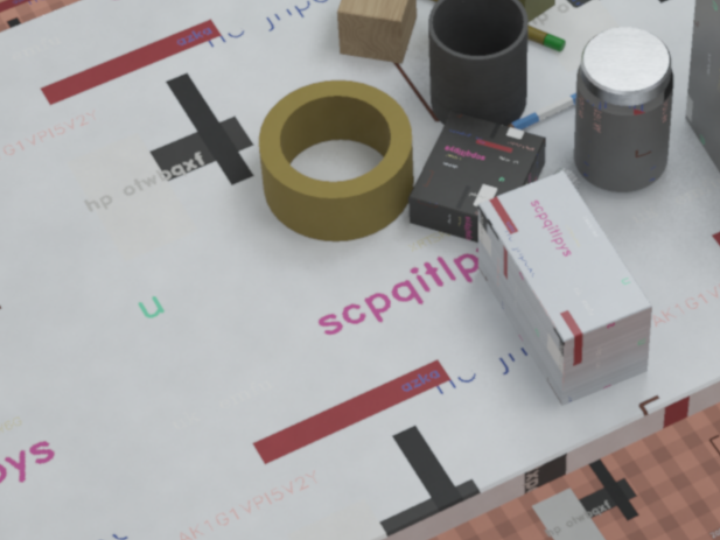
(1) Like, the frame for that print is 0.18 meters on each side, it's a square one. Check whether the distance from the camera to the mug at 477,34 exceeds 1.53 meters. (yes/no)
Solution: yes
